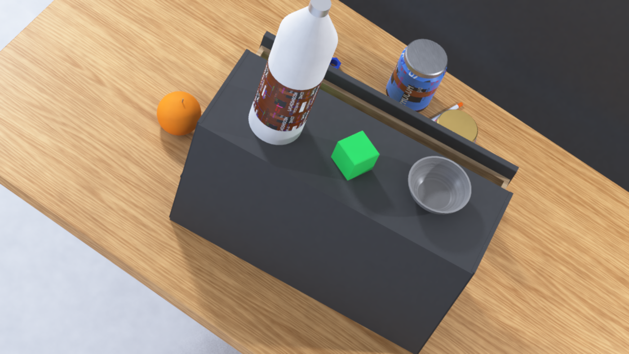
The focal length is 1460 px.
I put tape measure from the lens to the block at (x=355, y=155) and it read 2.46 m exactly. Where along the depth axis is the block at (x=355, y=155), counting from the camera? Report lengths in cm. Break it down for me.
Distance from the camera ≈ 246.0 cm (your figure)
Answer: 246.0 cm
